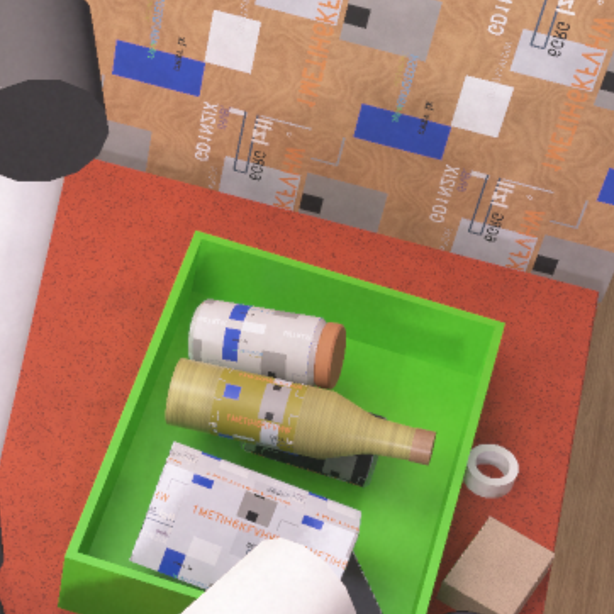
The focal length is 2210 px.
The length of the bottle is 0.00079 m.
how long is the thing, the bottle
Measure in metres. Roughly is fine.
Roughly 0.2 m. The 0.00079 m figure must have the wrong number or unit.
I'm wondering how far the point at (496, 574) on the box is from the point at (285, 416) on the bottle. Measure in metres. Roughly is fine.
Approximately 0.2 m.
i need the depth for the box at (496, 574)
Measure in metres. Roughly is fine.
Approximately 1.9 m.
